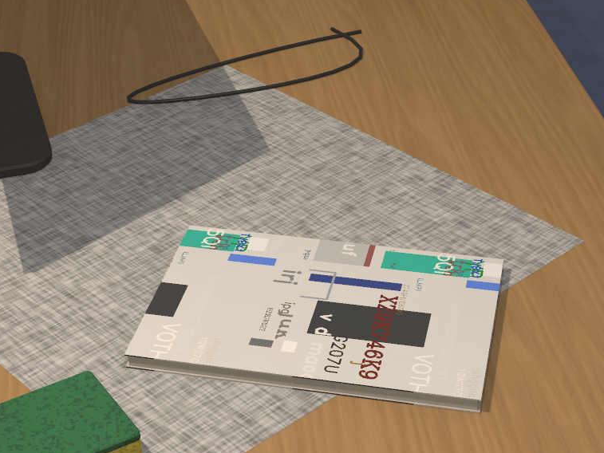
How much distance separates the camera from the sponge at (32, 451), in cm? 82.9 centimeters
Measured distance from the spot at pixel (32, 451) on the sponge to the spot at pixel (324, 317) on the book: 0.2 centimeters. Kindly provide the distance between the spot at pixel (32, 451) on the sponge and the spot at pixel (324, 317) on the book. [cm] It looks closer to 23.2 centimeters, so I'd double-check that 0.2 centimeters.
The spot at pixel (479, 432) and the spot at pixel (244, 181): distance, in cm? 34.3 centimeters
